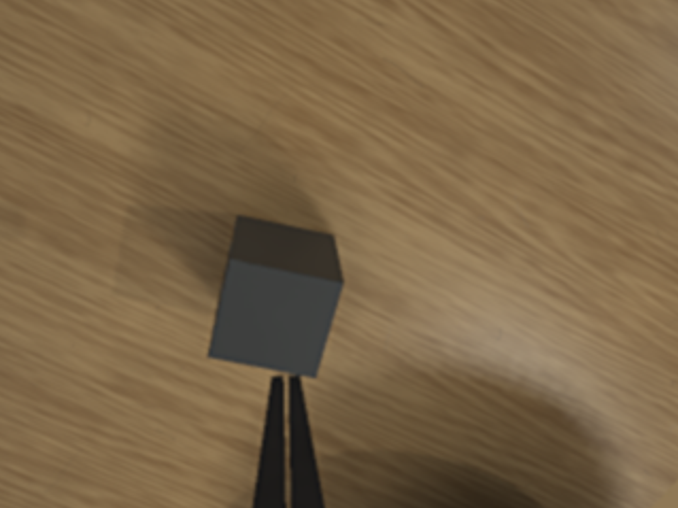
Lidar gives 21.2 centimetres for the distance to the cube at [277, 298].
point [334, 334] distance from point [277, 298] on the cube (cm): 6.1
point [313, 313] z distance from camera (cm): 21.6
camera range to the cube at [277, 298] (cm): 21.2
